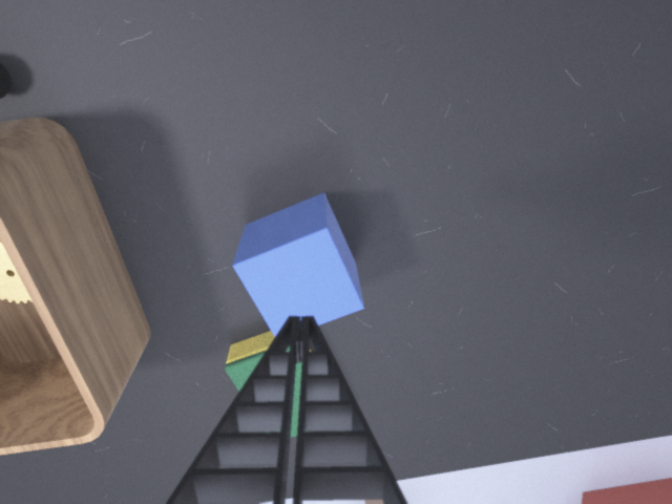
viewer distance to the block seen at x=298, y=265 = 0.265 meters.
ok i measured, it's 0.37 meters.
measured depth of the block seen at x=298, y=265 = 0.37 meters.
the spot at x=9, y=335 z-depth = 0.481 meters.
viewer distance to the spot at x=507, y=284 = 0.489 meters.
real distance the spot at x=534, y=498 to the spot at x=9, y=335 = 2.73 meters.
